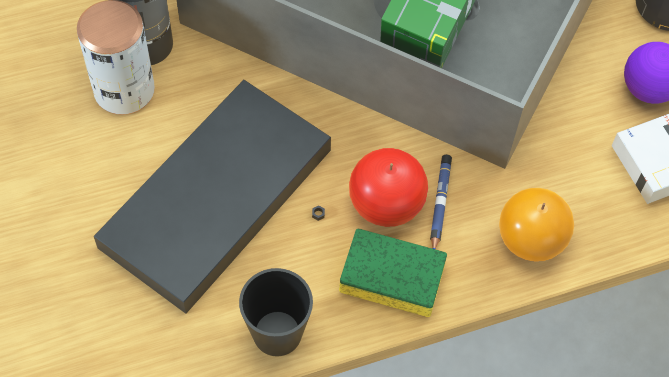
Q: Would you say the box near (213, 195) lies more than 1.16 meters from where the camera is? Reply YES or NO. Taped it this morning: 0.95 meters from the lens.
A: NO
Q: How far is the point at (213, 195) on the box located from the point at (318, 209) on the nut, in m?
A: ~0.08 meters
